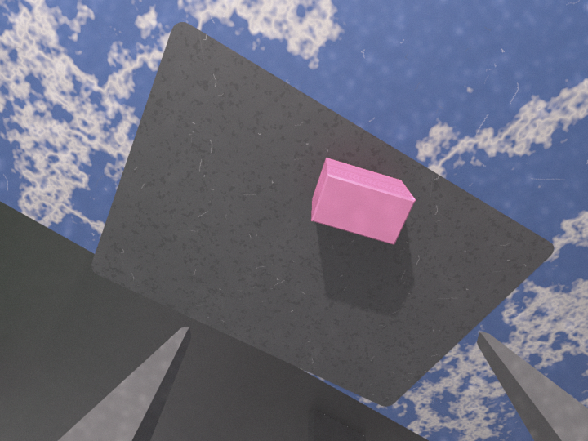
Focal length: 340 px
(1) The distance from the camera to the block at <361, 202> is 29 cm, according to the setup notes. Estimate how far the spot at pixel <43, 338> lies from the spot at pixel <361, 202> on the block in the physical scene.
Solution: 247.5 cm
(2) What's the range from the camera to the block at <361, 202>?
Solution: 29 cm
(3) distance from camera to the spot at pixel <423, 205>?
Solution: 34.9 cm
